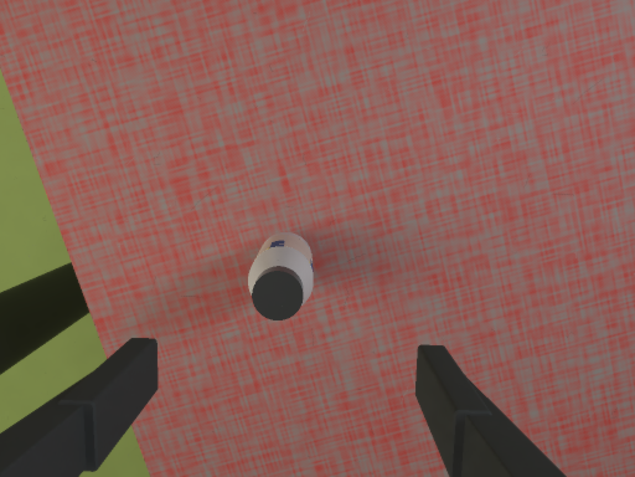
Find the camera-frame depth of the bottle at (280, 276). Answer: Approx. 11 inches
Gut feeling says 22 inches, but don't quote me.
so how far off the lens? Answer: Approx. 11 inches
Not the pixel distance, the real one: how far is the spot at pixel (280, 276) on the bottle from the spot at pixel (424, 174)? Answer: Approx. 6.5 inches
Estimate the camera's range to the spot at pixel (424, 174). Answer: Approx. 15 inches
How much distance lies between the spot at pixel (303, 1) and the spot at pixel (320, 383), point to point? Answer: Approx. 11.9 inches
